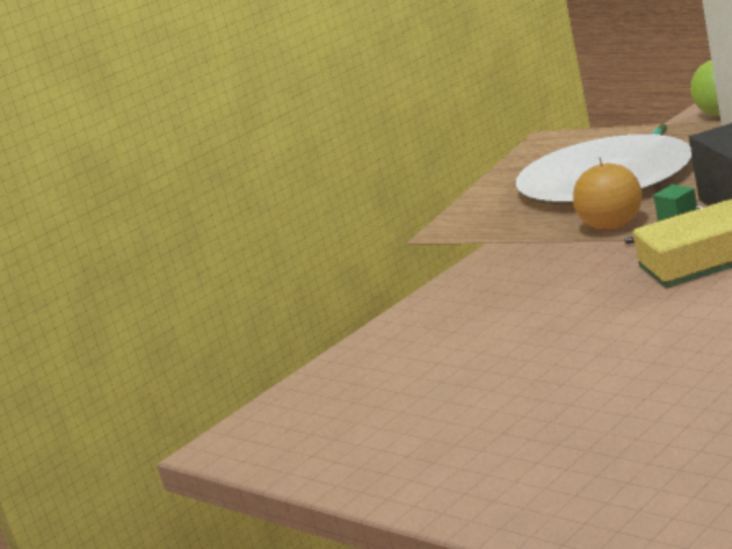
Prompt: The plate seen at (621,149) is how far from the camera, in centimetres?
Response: 169.2 centimeters

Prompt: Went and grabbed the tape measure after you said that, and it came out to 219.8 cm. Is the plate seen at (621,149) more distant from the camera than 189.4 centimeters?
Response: yes

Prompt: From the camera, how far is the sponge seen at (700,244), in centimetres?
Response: 171.9 centimeters

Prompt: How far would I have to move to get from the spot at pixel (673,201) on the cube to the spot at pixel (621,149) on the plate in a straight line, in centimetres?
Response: 32.3 centimeters

